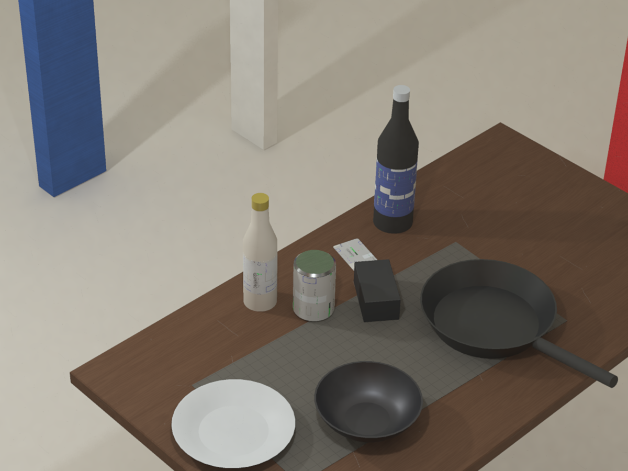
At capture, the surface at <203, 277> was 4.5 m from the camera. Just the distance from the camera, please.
4.5 m
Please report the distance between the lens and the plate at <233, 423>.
3 m
